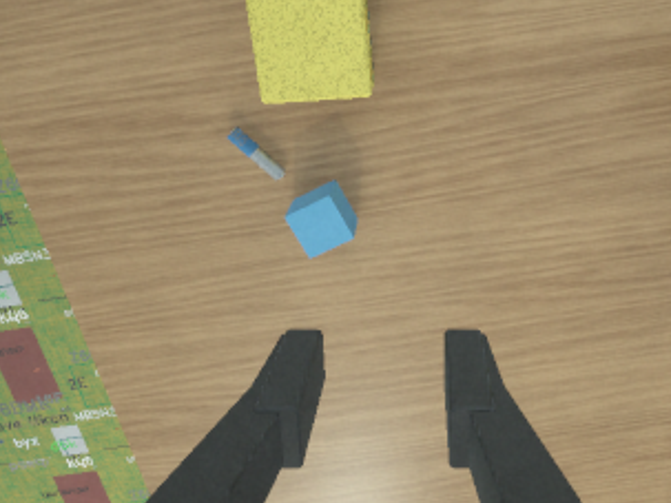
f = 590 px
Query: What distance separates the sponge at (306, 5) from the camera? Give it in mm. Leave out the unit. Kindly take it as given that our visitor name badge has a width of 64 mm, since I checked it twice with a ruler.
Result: 334
